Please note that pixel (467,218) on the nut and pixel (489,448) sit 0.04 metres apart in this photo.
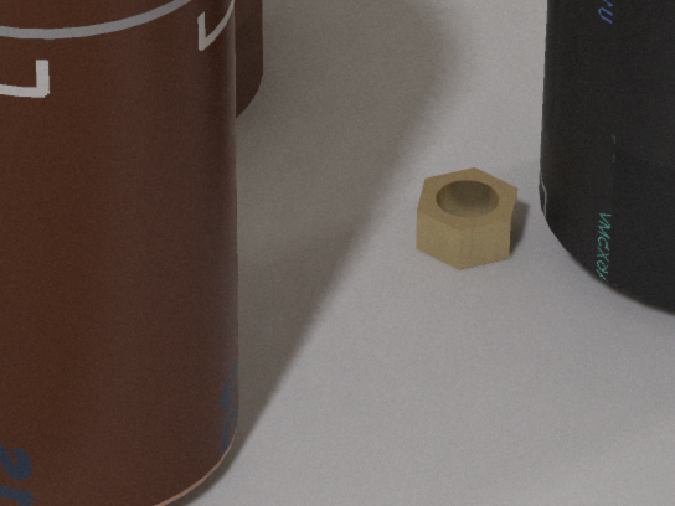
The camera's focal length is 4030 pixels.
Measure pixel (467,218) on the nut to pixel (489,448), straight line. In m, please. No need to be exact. It comes to 0.04 metres.
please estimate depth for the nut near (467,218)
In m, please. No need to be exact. The depth is 0.54 metres.
